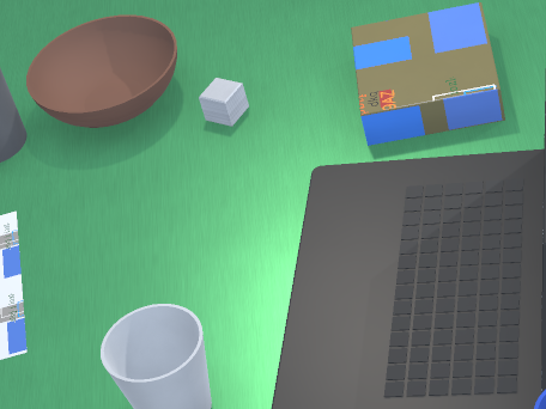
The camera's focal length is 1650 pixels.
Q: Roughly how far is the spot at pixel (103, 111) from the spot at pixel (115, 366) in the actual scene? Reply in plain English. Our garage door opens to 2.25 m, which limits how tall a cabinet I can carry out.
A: Going straight from the spot at pixel (103, 111) to the spot at pixel (115, 366) covers 0.38 m.
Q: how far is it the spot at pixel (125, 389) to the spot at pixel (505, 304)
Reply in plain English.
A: The Euclidean distance from the spot at pixel (125, 389) to the spot at pixel (505, 304) measures 0.34 m.
